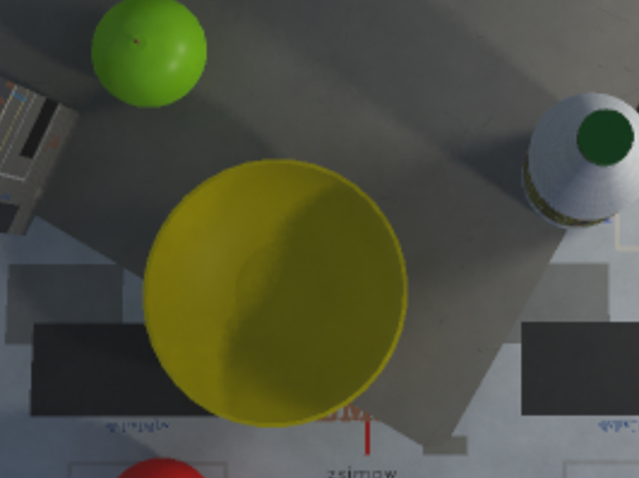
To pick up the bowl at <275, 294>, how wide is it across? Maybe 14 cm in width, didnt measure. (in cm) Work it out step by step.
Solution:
Depth ≈ 110.0 cm
Opposite edges: (142, 293), (407, 293)
Size in pixels = 407 − 142 = 265 px
Focal length ≈ 1610 px
Physical size = depth × size in pixels / focal length = 110.0 × 265 / 1610 = 18.1 cm
